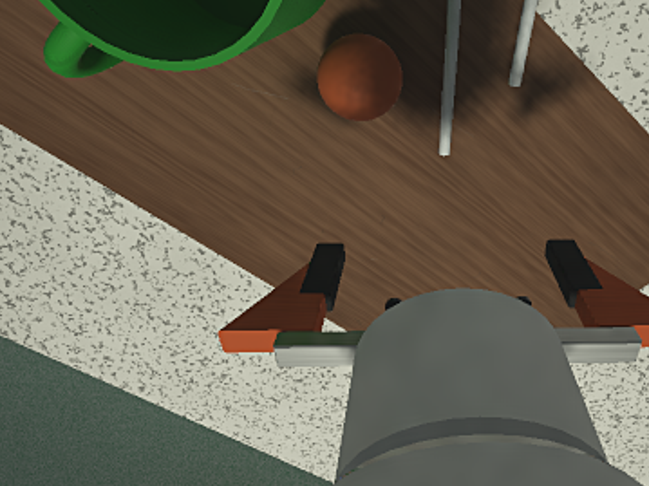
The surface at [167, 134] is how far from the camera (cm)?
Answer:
24.5 cm
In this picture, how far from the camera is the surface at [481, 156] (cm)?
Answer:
21.4 cm
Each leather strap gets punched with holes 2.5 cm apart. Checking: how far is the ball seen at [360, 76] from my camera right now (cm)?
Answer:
16.5 cm
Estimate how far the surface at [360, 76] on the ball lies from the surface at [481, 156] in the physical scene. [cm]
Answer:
9 cm
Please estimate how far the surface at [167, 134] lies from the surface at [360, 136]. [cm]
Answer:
10.7 cm
